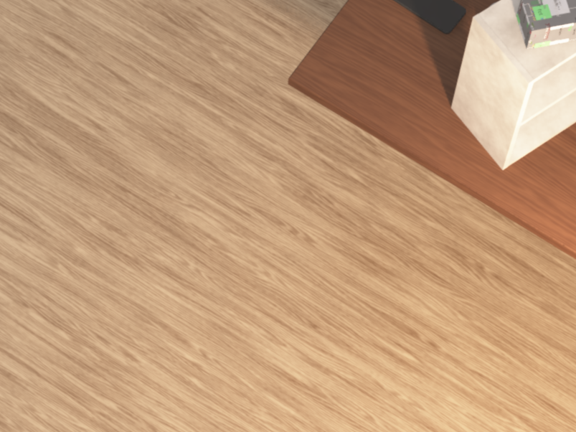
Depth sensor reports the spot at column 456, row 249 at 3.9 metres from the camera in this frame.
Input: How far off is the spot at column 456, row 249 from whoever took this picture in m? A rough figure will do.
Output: 3.9 metres.
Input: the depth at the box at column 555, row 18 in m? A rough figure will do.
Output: 3.1 metres.
